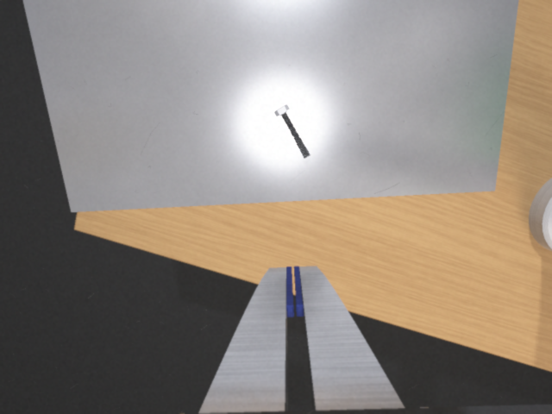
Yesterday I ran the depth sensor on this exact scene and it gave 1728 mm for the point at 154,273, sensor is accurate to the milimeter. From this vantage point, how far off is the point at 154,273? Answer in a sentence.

The point at 154,273 sits 1728 mm from the camera.

